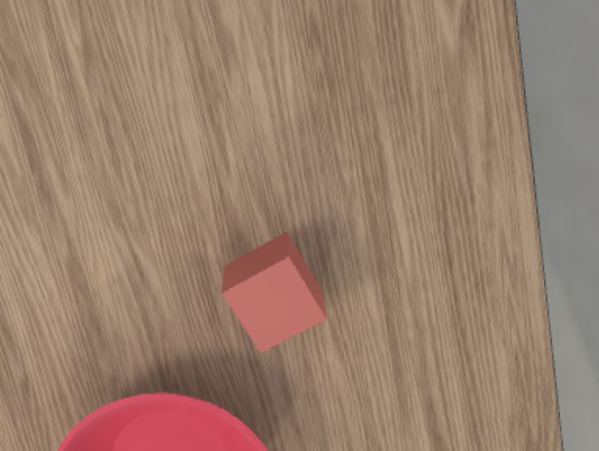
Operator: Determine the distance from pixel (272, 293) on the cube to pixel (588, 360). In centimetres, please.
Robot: 102.9 centimetres
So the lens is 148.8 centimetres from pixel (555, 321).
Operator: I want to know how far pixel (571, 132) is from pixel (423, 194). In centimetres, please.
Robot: 81 centimetres
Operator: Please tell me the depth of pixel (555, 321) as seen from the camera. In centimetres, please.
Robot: 148.8 centimetres
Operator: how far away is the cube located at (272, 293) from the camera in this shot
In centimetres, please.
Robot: 43.8 centimetres
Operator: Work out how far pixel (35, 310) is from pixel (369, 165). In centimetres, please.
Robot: 21.1 centimetres
